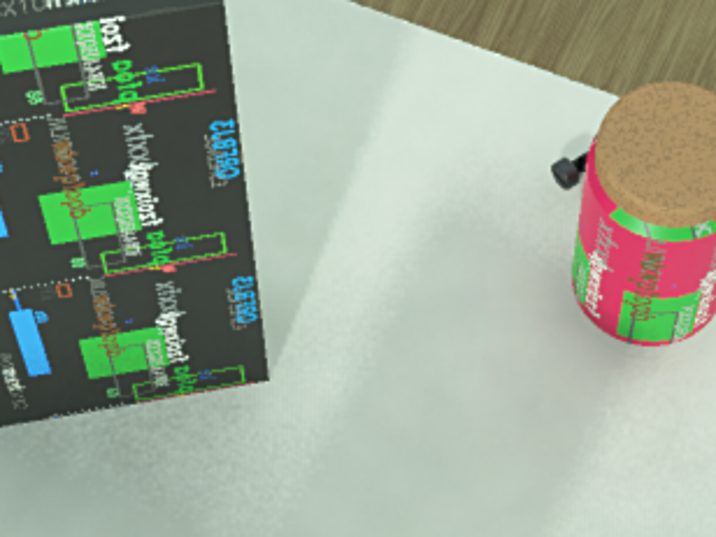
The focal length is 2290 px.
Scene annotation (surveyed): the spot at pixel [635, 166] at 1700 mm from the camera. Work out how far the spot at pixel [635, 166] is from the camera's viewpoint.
1700 mm
